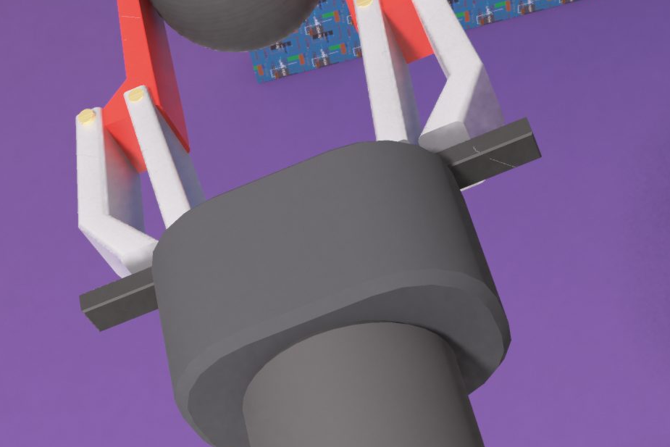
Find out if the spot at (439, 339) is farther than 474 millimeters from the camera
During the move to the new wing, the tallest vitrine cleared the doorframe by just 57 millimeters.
No.
